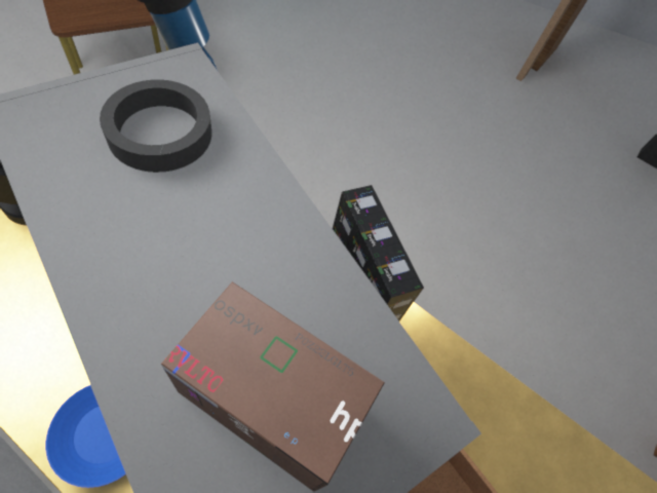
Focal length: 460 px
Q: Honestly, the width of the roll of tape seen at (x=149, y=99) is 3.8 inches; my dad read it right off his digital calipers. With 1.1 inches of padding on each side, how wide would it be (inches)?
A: 6 inches
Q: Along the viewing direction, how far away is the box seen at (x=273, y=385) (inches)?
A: 11 inches
